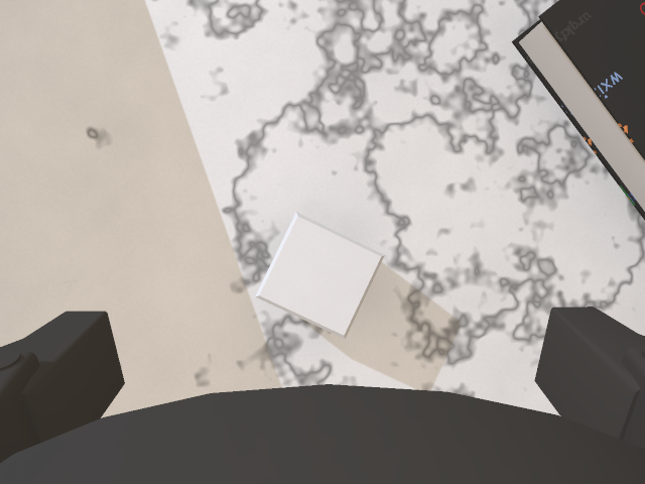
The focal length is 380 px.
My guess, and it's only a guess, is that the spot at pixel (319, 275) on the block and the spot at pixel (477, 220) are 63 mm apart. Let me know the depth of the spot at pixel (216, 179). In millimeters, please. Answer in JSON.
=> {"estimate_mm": 146}
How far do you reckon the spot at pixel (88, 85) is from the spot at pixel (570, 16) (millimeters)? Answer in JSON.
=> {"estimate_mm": 177}
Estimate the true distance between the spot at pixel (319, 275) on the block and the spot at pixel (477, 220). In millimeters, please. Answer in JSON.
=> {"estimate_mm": 72}
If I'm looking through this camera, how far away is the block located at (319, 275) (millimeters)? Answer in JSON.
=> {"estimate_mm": 123}
